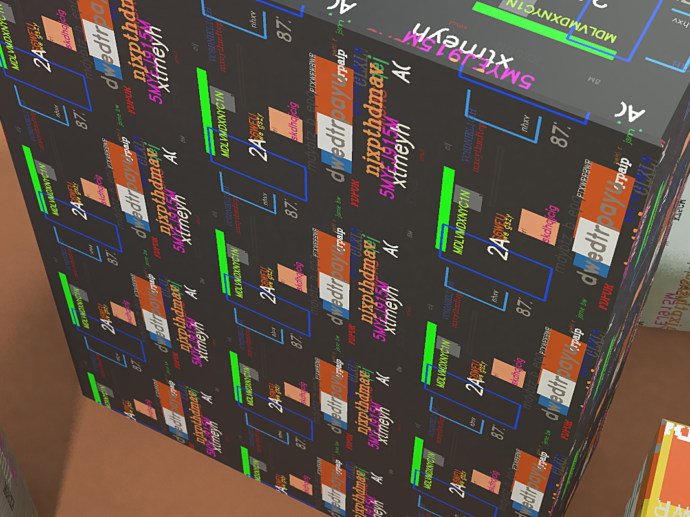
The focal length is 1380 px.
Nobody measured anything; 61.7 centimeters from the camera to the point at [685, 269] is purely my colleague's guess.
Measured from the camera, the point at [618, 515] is 40 centimeters away.
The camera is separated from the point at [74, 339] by 39.1 centimeters.
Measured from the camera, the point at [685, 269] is 41 centimeters away.
